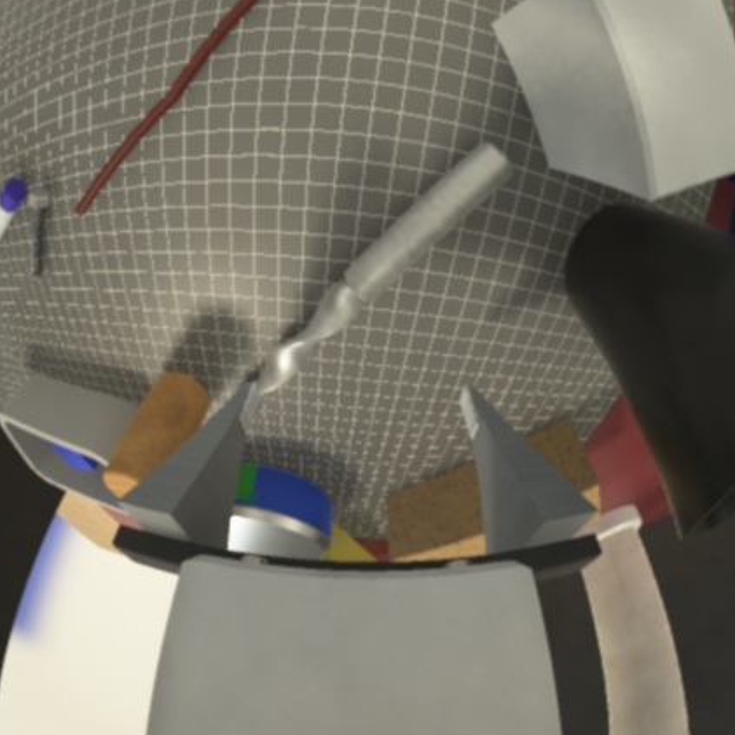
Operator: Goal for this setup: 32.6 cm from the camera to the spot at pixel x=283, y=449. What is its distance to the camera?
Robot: About 16.4 cm
